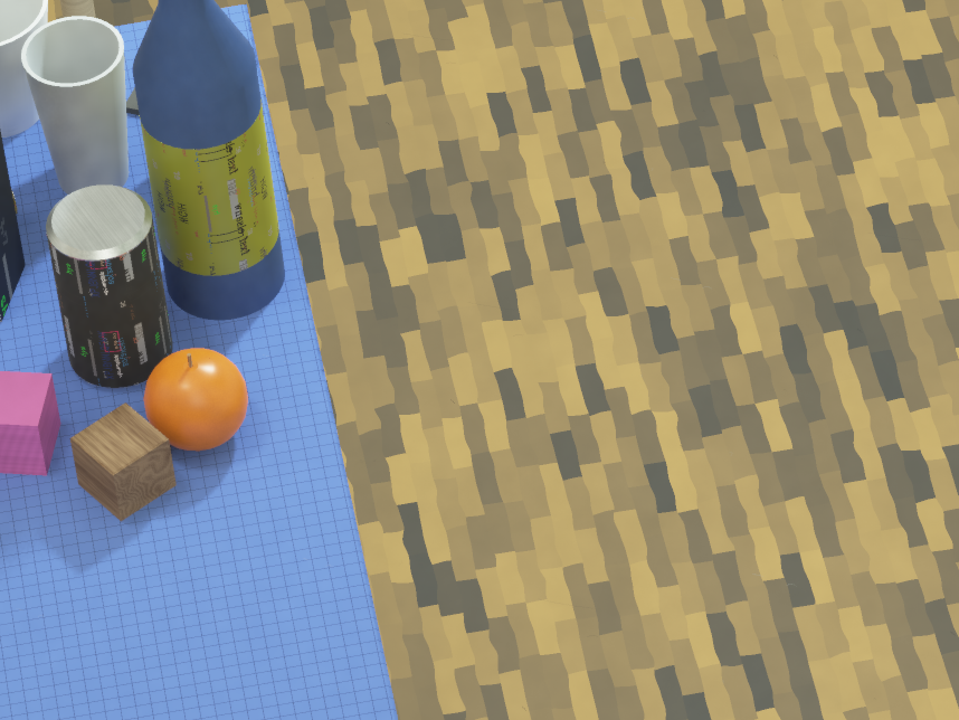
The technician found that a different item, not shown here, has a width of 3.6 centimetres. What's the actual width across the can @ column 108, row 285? Around 7 centimetres
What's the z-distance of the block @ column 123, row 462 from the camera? Around 348 centimetres
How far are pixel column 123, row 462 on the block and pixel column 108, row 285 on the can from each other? Around 11 centimetres
